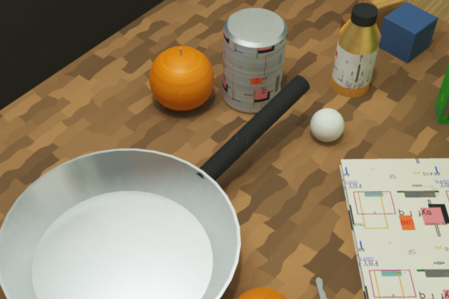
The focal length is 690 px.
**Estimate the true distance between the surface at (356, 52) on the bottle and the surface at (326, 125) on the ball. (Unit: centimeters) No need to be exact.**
10

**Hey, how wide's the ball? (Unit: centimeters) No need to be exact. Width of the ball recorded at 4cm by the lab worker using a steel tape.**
4

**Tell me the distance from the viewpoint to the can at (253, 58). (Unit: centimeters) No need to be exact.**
82

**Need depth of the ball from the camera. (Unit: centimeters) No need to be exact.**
83

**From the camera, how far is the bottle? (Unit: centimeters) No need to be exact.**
86

